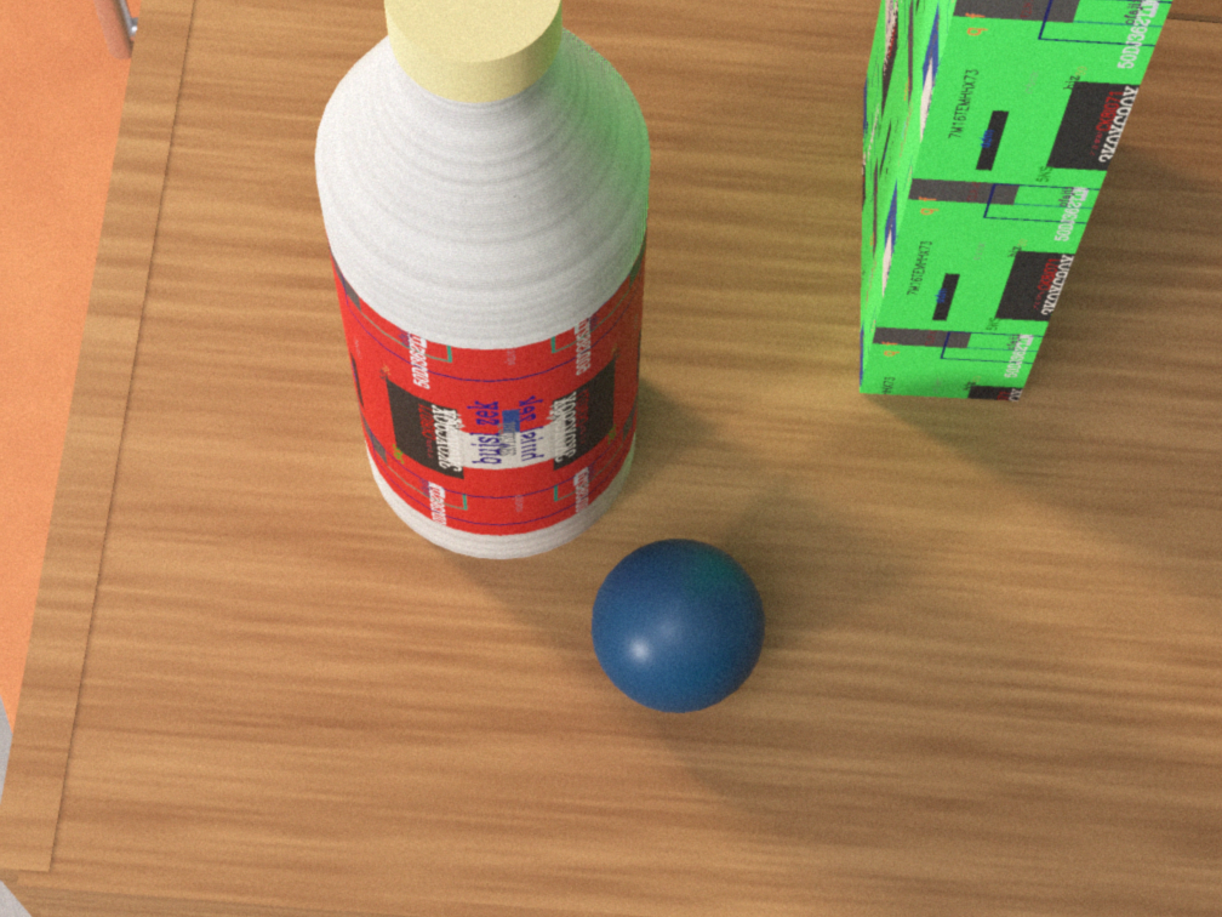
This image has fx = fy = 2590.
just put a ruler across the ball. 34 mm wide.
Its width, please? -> 34 mm.
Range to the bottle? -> Approximately 427 mm.
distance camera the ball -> Approximately 503 mm.
